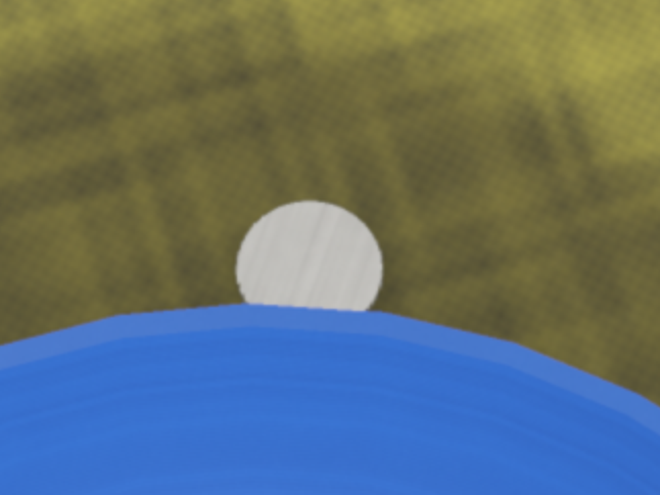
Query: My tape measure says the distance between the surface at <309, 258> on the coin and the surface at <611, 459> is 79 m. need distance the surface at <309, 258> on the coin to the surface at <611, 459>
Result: About 79 mm, going by the photo. Is 79 m a typo?
